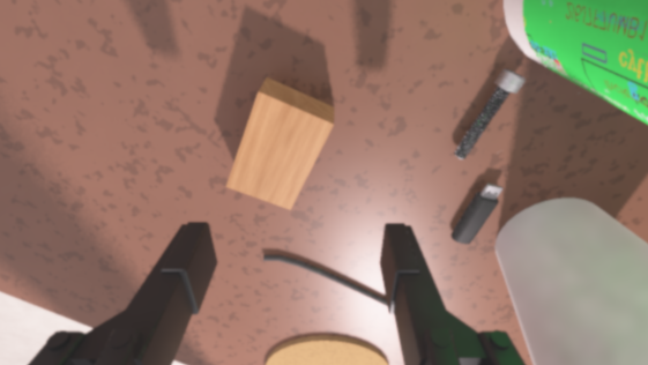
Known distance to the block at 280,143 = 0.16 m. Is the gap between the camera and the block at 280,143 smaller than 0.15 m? Nope.
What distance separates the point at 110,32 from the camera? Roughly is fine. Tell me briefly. Measured from the camera, the point at 110,32 is 0.15 m away.
